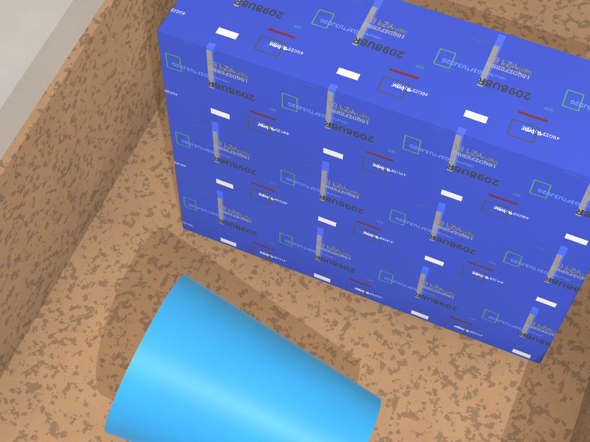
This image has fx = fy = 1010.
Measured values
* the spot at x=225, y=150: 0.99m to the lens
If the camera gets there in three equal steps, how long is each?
0.33m.
